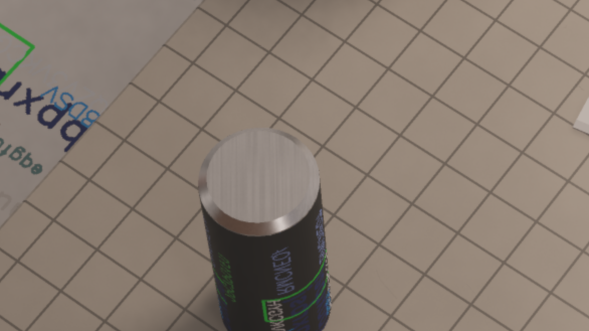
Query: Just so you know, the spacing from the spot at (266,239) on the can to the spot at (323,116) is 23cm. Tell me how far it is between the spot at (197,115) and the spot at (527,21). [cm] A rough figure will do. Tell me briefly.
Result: I get 22cm.
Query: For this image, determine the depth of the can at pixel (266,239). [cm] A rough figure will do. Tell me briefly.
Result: 143cm.
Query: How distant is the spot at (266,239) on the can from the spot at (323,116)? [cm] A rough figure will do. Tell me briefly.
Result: I get 23cm.
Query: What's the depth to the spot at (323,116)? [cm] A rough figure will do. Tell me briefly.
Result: It's 165cm away.
